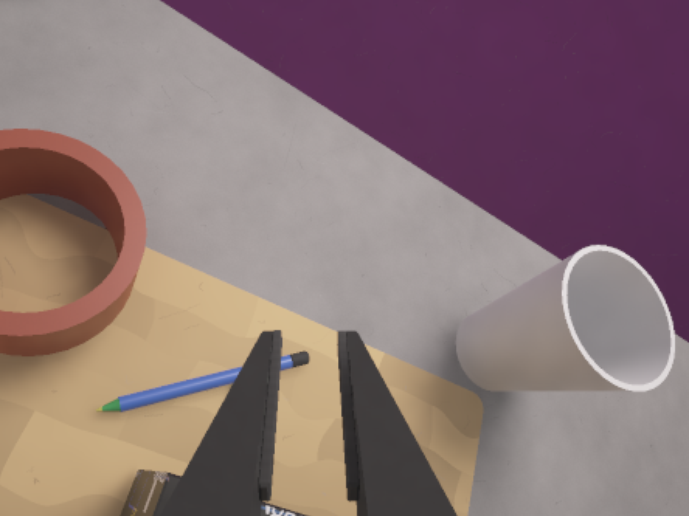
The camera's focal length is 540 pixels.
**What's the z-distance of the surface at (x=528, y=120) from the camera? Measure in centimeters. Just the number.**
71.3

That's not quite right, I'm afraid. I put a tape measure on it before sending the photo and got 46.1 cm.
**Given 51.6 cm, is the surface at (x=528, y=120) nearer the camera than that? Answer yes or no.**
Yes

